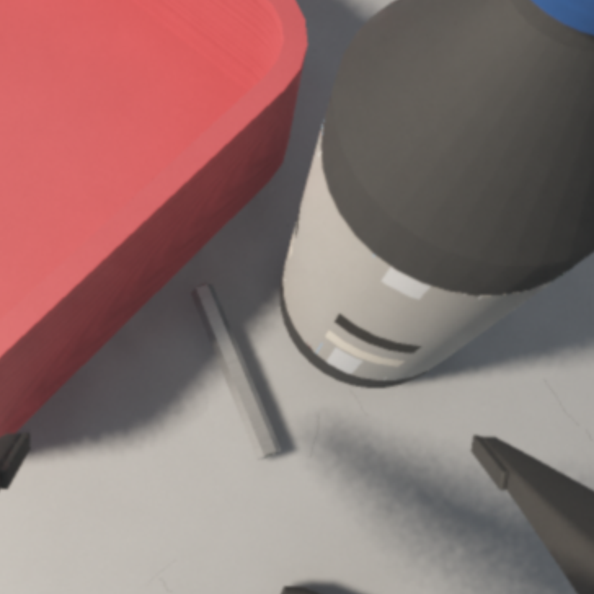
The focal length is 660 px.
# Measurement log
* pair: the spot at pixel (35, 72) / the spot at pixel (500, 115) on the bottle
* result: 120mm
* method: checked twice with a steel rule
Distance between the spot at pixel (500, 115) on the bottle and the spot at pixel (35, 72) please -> 120mm
